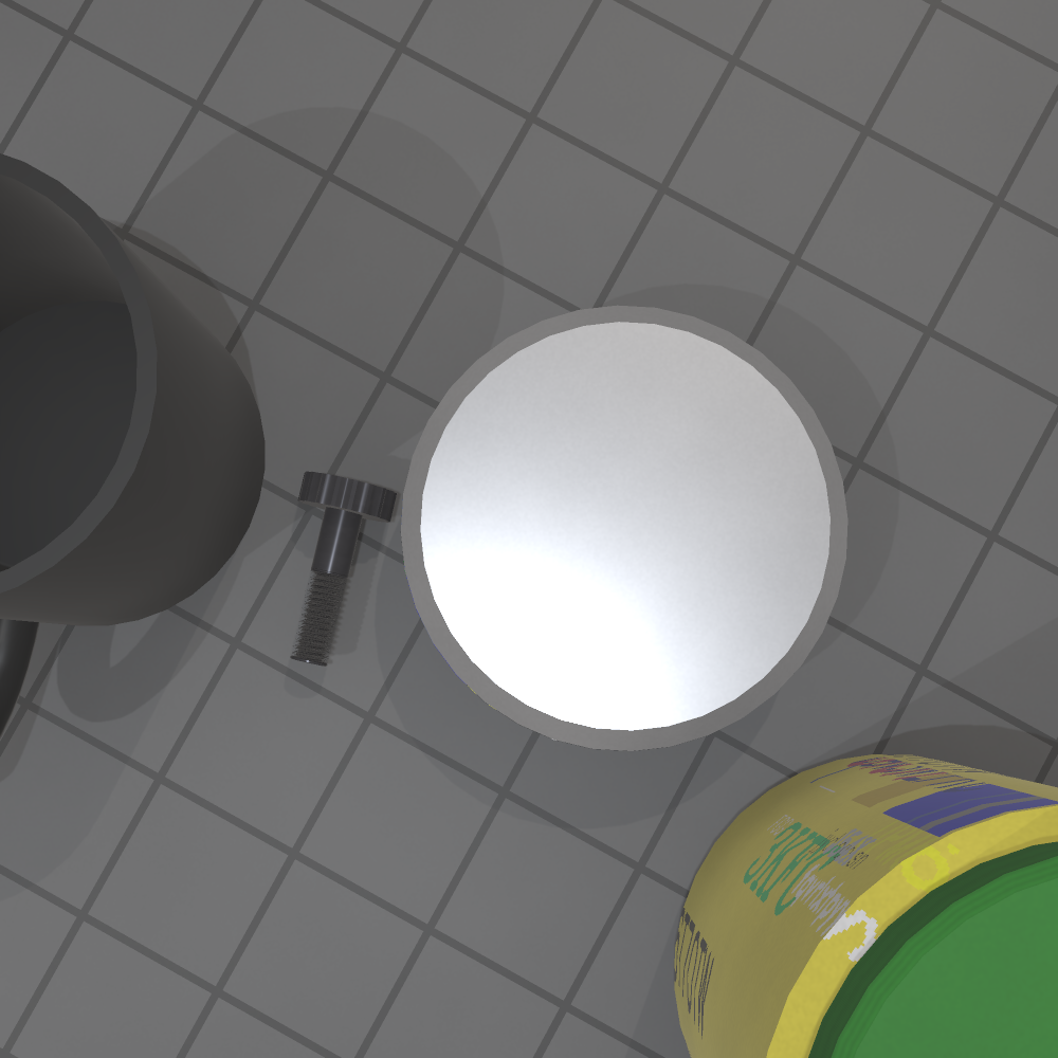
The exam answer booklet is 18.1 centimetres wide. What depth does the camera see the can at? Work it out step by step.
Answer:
Physical span ≈ 8.4 cm
Edge pixels: (401, 528), (846, 528)
Span in the image = 846 - 401 = 445 px
Focal length ≈ 1700 px
Depth = focal length * physical span / span in the image = 1700 * 8.4 / 445 = 32.1 cm
